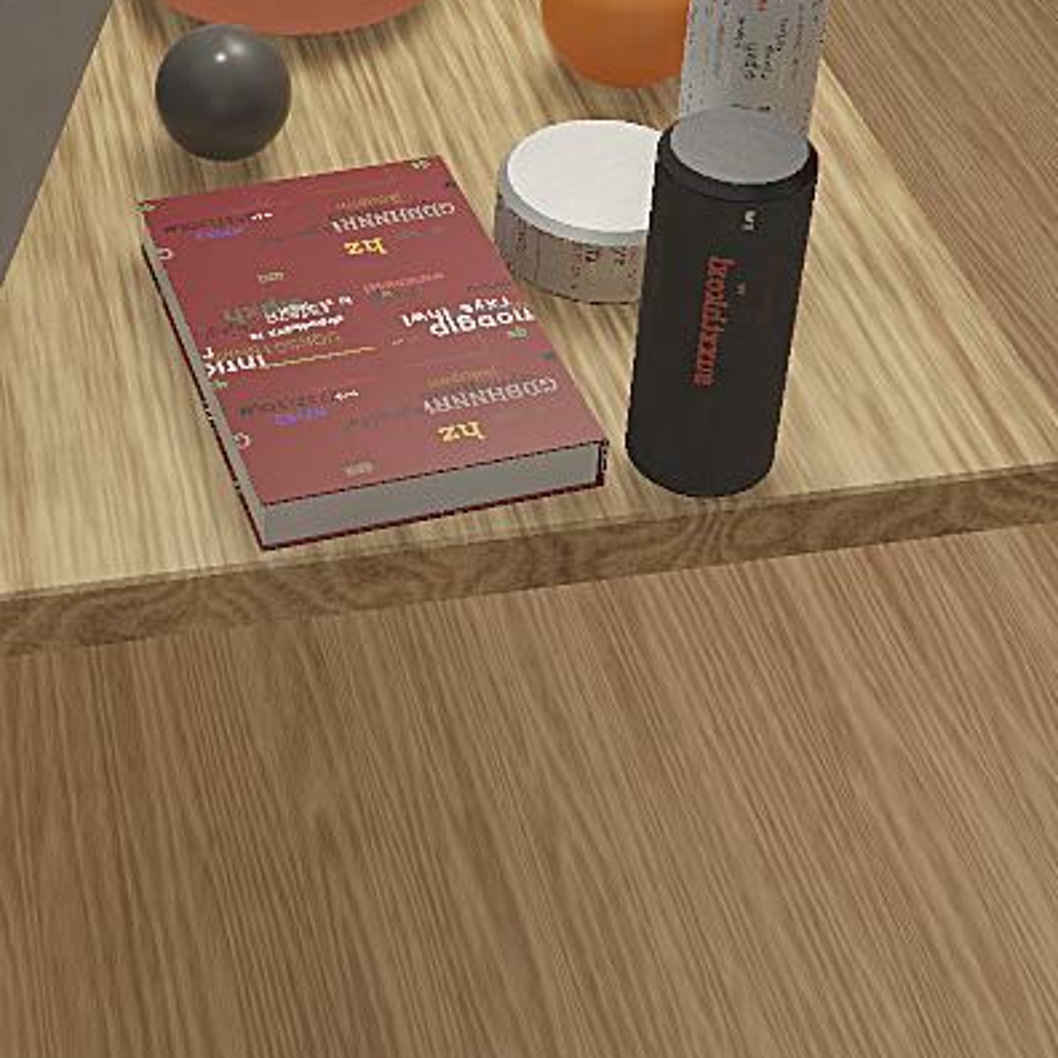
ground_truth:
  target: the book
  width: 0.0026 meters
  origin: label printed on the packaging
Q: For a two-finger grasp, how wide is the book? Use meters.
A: It looks closer to 0.127 meters, so I'd double-check that 0.0026 meters.
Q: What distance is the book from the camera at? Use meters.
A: 0.906 meters
